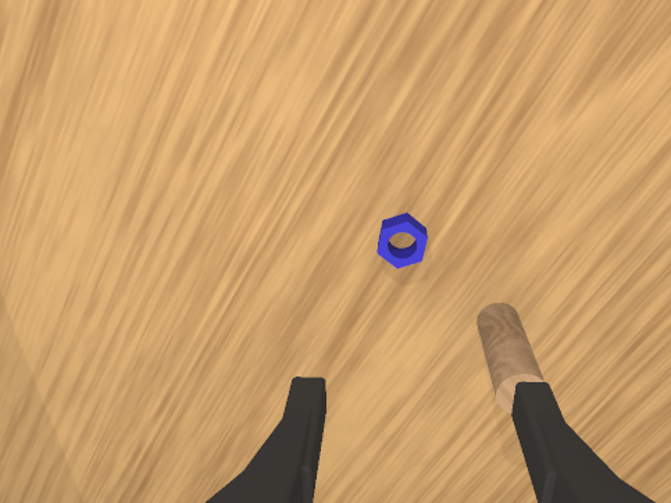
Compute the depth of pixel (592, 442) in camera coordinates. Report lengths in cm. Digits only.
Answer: 35.3
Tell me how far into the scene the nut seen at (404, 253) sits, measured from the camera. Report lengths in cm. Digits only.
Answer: 29.6
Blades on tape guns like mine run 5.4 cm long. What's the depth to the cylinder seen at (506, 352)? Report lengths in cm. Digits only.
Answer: 27.1
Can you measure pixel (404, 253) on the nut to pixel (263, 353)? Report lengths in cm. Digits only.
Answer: 11.8
